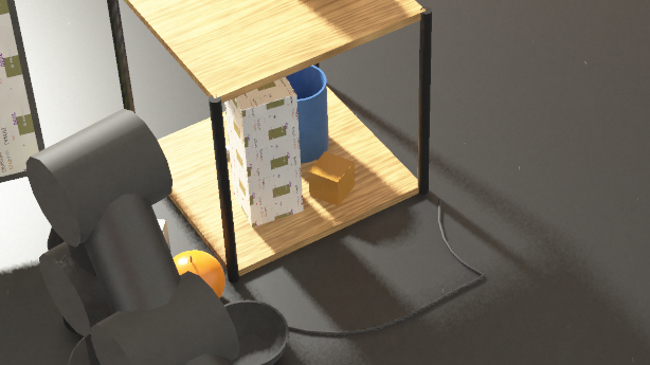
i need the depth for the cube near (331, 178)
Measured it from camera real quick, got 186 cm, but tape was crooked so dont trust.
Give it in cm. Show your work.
Actual size ≈ 6.3 cm
Edge pixels: (310, 170), (352, 186)
Size in the image = √((352 - 310)² + (186 - 170)²) = 45 px
Focal length ≈ 1560 px
Depth = focal length · actual size / size in the image = 1560 · 6.3 / 45 = 218.4 cm
